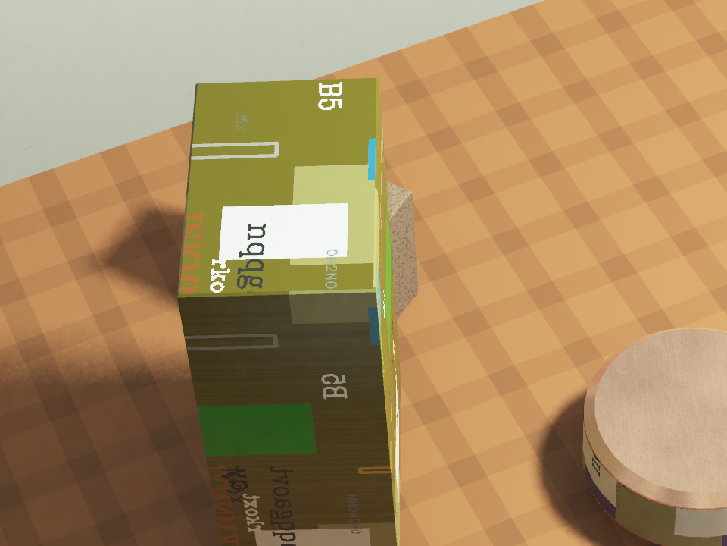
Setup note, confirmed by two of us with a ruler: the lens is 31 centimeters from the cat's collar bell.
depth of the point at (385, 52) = 140 centimeters
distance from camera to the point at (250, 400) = 78 centimeters
